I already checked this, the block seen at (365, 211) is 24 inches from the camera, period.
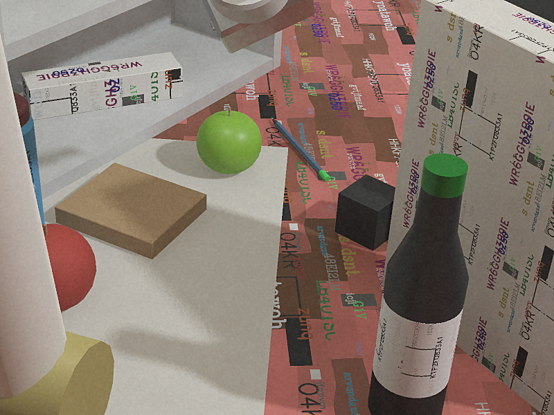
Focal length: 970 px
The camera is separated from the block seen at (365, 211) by 24 inches.
